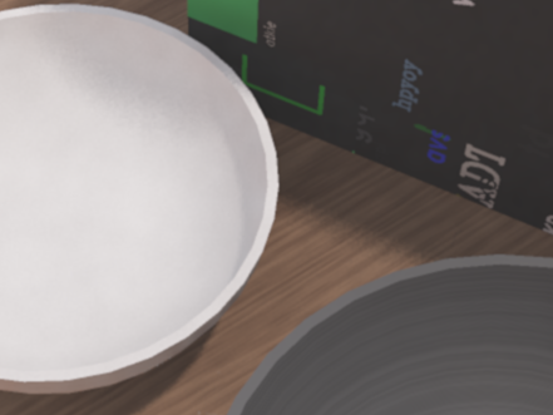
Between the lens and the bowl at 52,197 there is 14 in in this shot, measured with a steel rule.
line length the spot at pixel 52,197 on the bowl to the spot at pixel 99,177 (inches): 0.5
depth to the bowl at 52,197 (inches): 14
